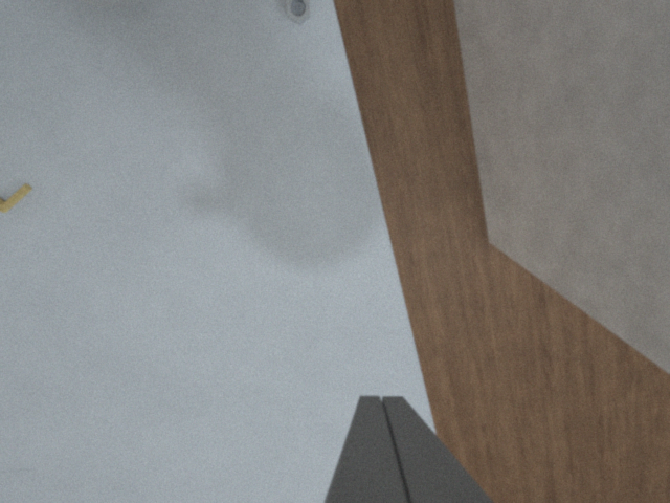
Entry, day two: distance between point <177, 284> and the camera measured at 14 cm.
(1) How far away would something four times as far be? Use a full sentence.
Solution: That comes to 56 cm.
